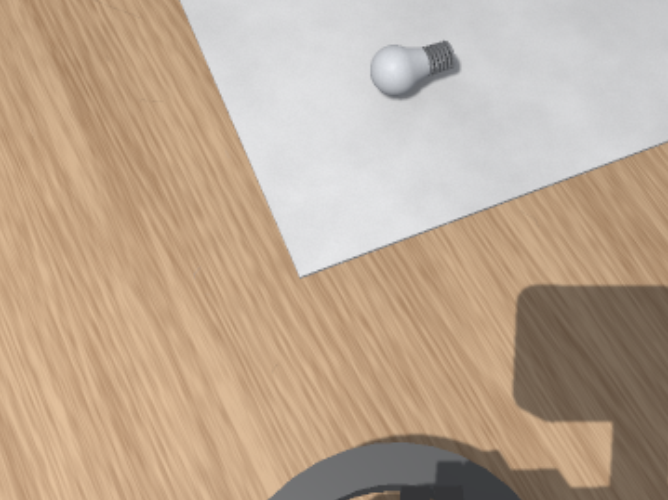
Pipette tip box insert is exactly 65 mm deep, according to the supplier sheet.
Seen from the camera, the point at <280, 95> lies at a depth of 279 mm.
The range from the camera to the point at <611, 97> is 281 mm.
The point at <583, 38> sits 295 mm from the camera.
